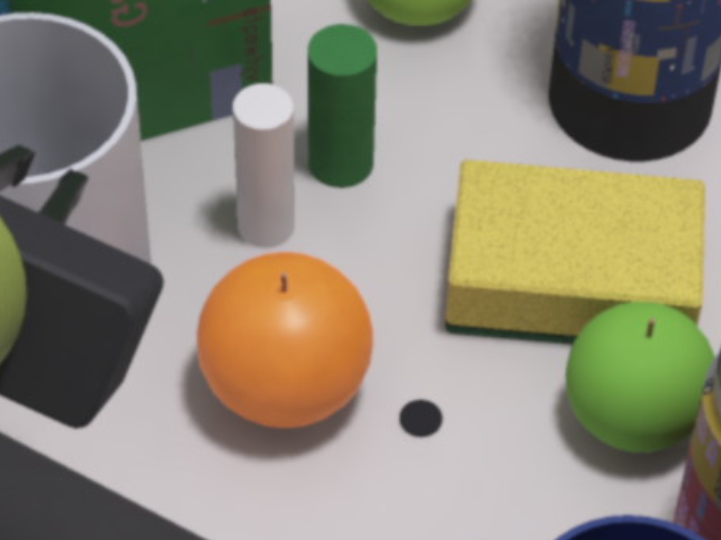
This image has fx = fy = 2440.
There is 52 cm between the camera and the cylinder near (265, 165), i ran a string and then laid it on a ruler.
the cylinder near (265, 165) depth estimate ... 52 cm.
